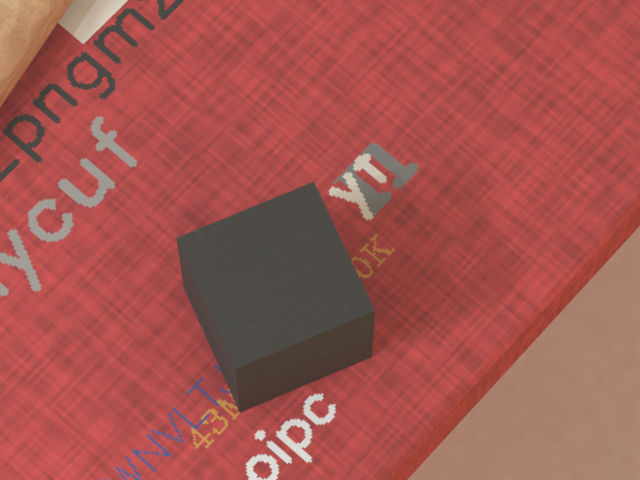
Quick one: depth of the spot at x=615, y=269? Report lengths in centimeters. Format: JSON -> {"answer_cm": 142.3}
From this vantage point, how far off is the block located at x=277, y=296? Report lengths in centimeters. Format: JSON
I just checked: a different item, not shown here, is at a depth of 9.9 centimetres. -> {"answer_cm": 70.6}
